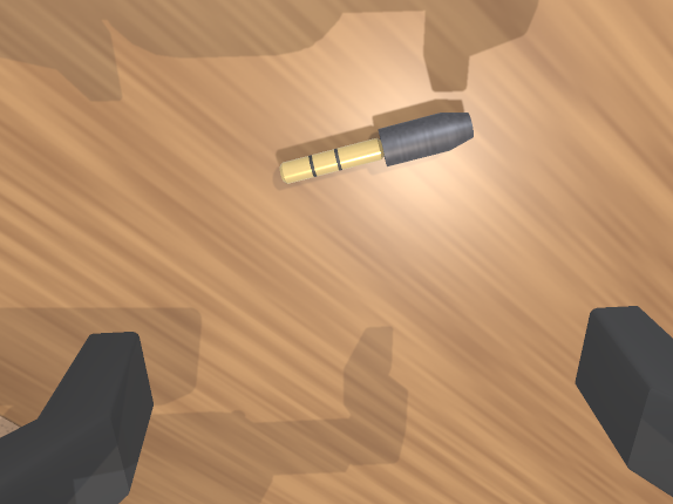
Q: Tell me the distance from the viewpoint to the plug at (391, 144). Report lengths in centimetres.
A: 17.4
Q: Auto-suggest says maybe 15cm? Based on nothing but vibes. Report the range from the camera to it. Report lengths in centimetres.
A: 17.4
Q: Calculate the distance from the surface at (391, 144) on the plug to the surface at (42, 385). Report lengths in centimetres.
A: 15.4
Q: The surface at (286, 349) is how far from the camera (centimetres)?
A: 21.9
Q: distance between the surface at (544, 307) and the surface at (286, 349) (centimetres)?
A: 9
